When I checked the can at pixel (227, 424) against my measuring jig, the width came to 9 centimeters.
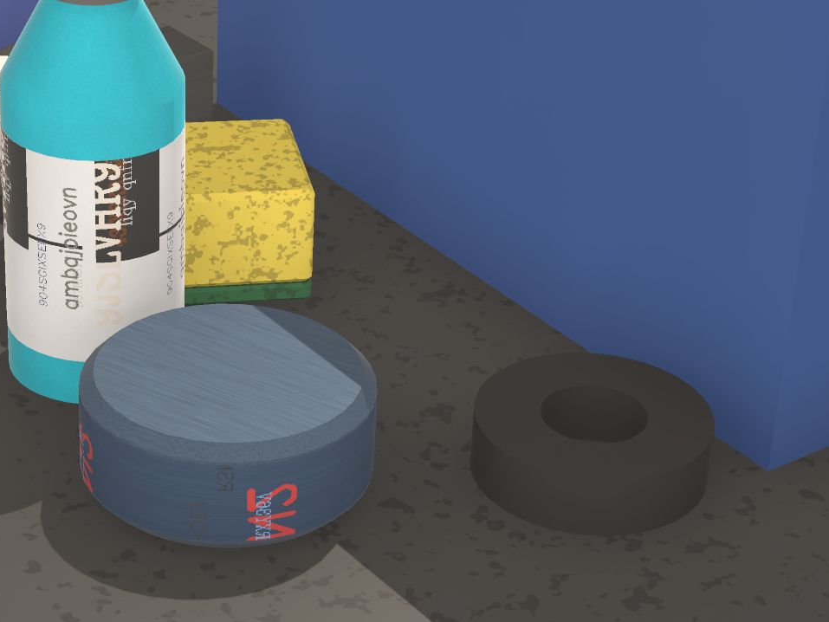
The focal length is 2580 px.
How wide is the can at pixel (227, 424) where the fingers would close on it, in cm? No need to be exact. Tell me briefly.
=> 9 centimeters wide.
